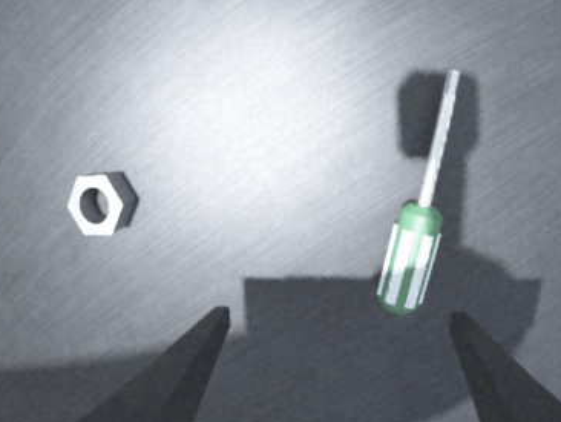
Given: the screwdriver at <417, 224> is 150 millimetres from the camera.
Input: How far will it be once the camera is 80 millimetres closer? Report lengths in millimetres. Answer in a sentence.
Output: That comes to 70 millimetres.
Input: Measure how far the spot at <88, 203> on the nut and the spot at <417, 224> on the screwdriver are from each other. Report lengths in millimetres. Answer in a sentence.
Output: From the spot at <88, 203> on the nut to the spot at <417, 224> on the screwdriver it is 140 millimetres.
